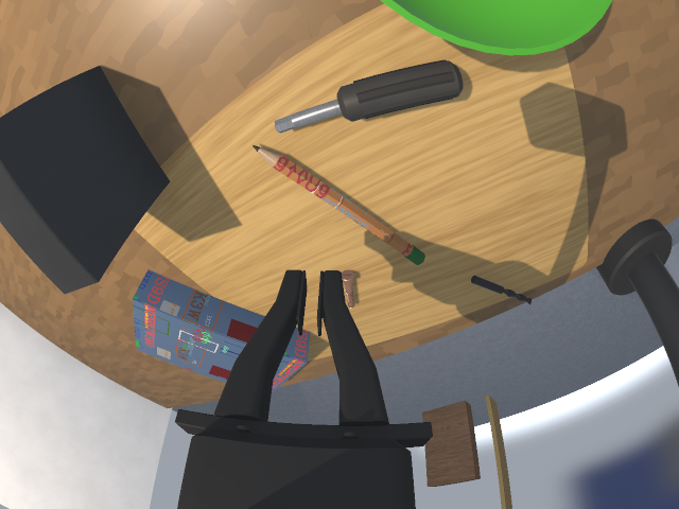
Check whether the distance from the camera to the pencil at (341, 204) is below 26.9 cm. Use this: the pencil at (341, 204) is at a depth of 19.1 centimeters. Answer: yes
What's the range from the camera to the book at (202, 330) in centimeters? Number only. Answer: 25.5
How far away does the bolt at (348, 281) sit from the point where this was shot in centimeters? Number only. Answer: 23.8
